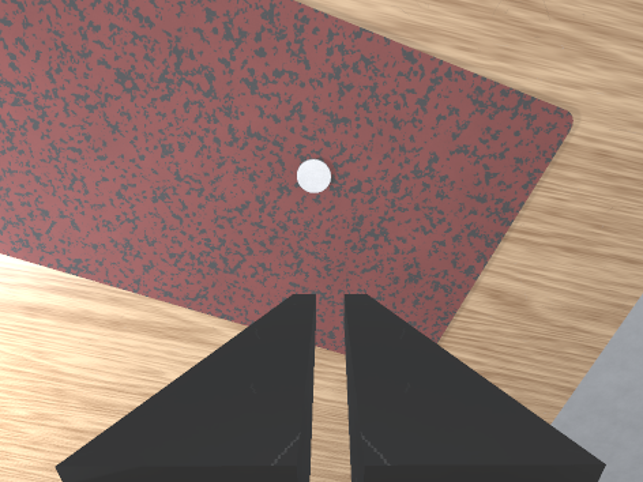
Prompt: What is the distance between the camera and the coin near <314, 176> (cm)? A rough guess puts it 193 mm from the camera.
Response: 23.5

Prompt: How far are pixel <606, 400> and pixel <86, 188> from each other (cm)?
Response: 151.9

